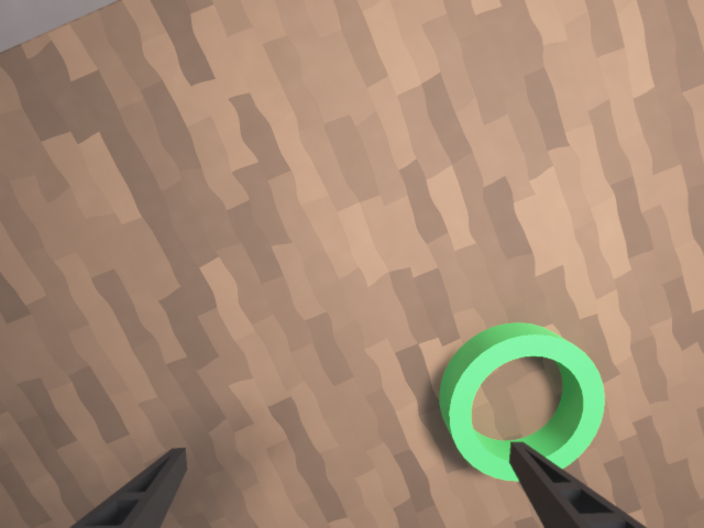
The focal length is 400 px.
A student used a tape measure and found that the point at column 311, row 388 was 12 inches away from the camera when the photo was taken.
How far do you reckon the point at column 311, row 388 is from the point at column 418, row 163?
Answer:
7.2 inches
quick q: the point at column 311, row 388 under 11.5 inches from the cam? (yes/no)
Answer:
No
